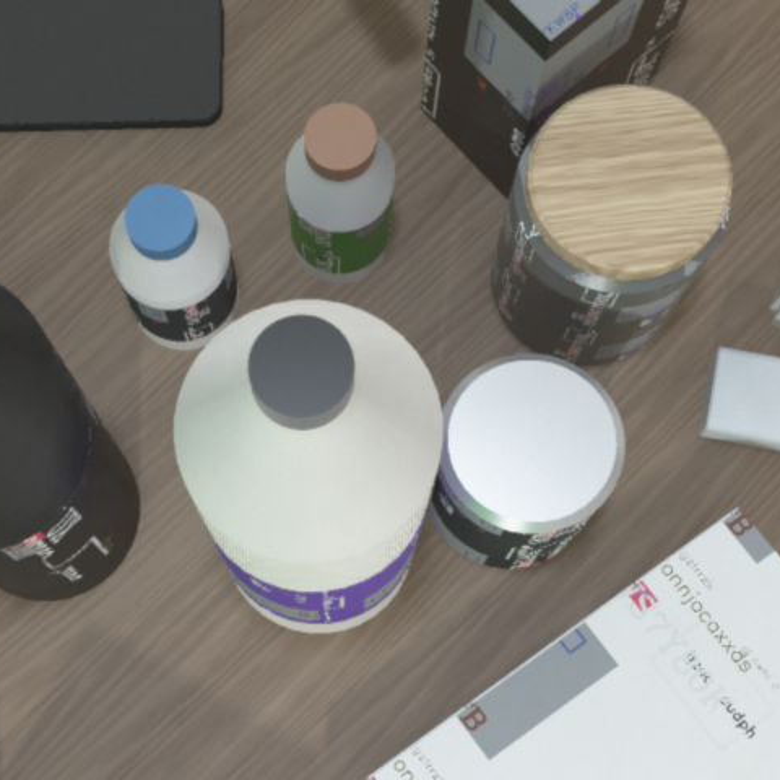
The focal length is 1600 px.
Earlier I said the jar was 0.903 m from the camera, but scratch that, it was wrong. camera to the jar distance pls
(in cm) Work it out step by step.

Actual size ≈ 8.2 cm
Endpoints: (519, 165), (691, 280)
Size in the image = √((691 - 519)² + (280 - 165)²) = 207 px
Distance from the camera = focal length · actual size / size in the image = 1600 · 8.2 / 207 = 63.4 cm
